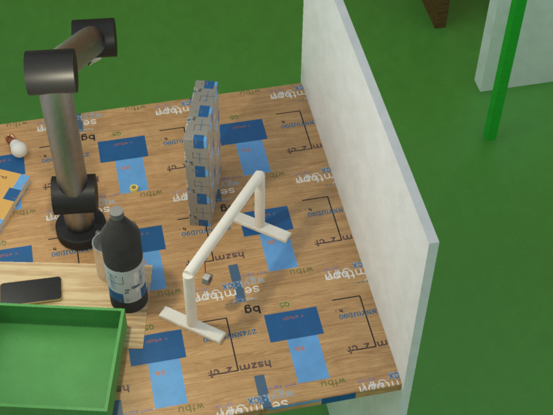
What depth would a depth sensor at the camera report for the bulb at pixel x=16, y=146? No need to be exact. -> 2.9 m
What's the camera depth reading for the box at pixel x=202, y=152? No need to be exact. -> 2.5 m
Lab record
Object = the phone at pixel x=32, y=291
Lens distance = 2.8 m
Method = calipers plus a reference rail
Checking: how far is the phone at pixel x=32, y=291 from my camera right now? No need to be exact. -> 2.8 m
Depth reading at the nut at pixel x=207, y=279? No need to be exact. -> 2.7 m
